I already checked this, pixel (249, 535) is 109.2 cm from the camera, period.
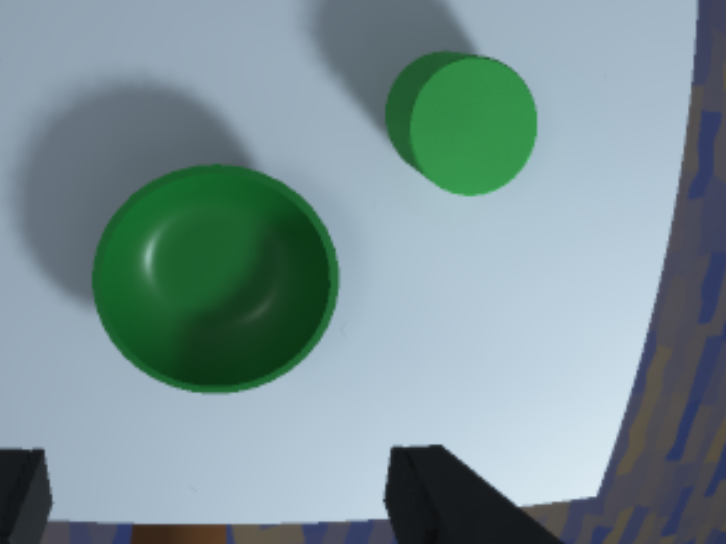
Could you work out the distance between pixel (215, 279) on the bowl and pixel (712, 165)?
about 103.7 cm
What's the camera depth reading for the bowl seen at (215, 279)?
about 23.3 cm
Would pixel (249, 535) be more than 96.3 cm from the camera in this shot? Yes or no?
yes
